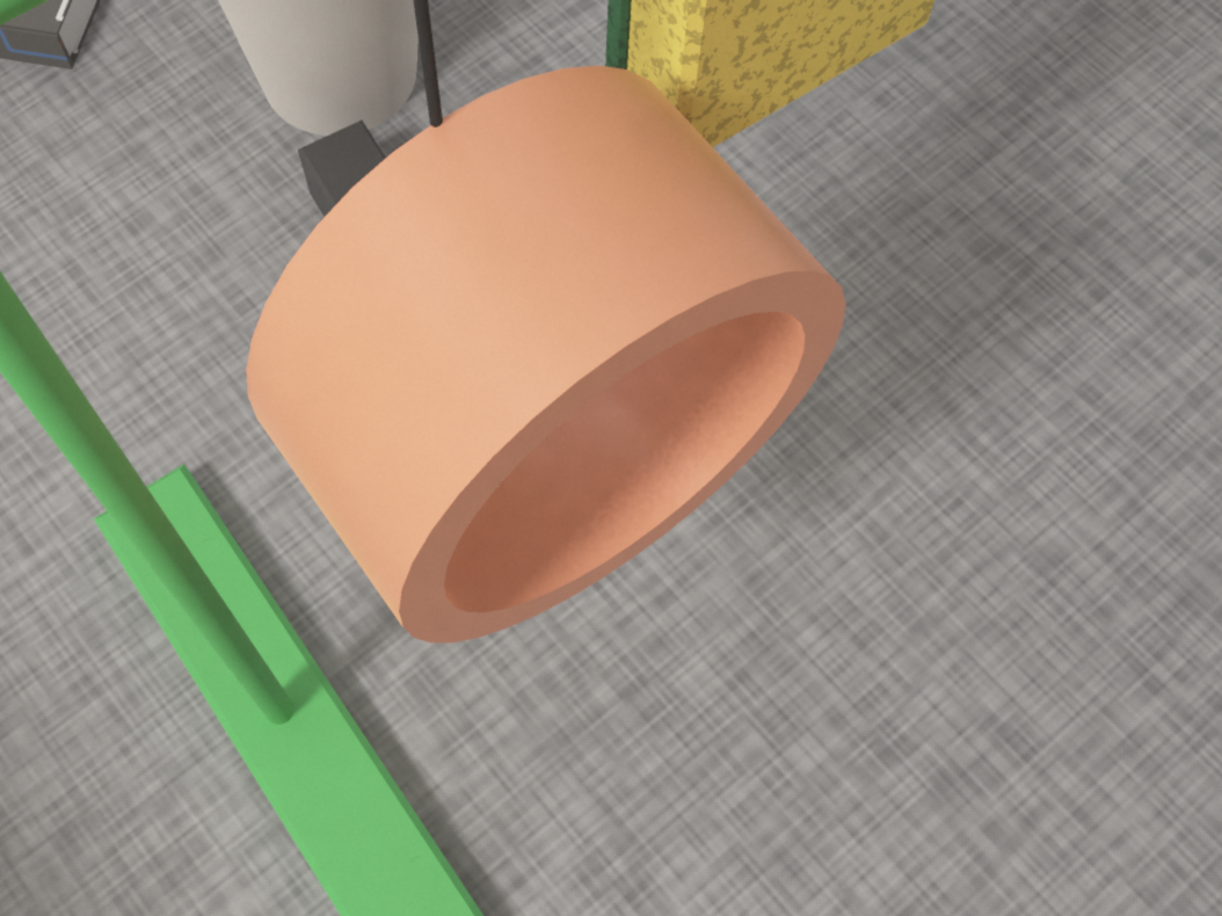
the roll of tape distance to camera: 202 millimetres
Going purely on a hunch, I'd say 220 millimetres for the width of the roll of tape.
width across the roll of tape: 87 millimetres
